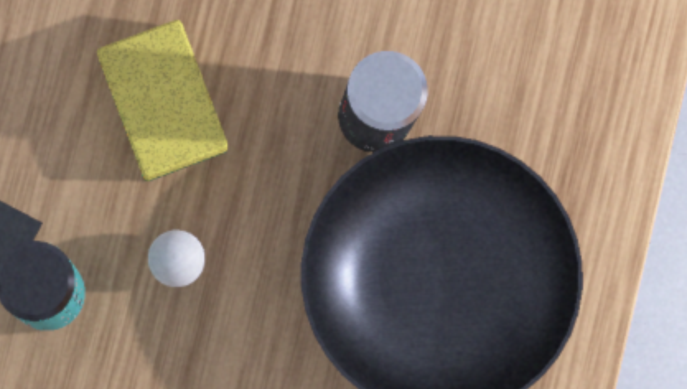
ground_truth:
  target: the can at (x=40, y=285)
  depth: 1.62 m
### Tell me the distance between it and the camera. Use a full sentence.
The distance from the camera to the can at (x=40, y=285) is 1.62 m.

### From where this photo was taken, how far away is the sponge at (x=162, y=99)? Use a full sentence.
The sponge at (x=162, y=99) is at a depth of 1.74 m.

